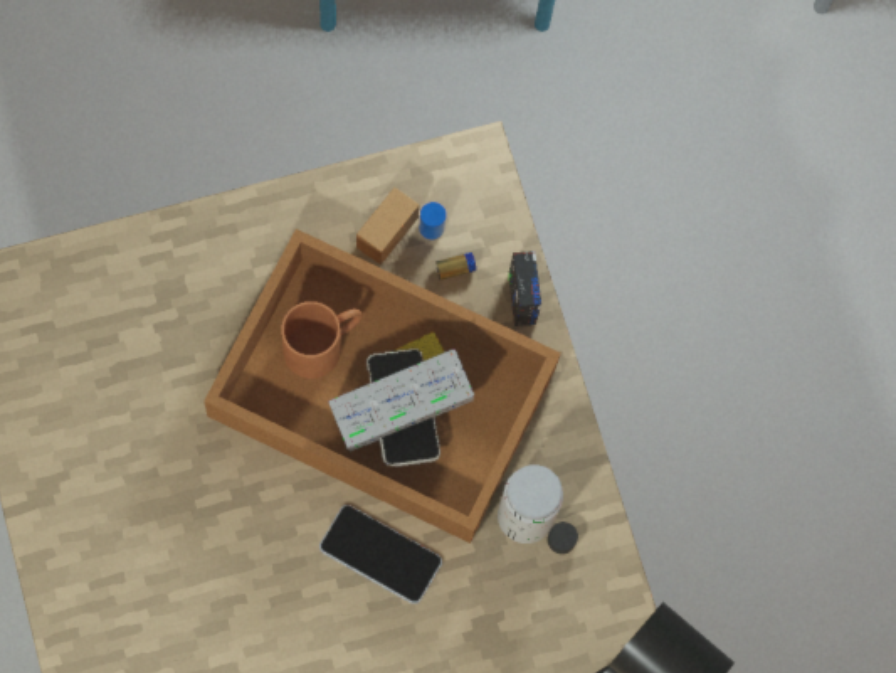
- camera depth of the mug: 2.8 m
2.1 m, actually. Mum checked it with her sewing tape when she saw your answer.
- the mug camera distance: 2.1 m
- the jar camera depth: 2 m
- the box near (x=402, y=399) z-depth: 2 m
